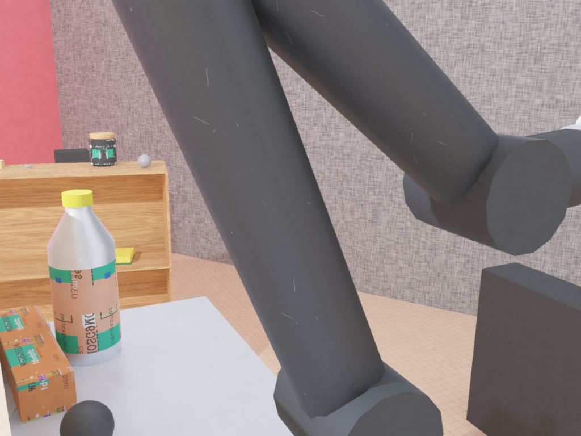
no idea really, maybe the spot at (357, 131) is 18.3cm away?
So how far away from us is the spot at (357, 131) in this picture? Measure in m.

roughly 3.039 metres

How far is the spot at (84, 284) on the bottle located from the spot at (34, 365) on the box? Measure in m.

roughly 0.091 metres

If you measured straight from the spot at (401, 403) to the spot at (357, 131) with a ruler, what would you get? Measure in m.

roughly 2.847 metres

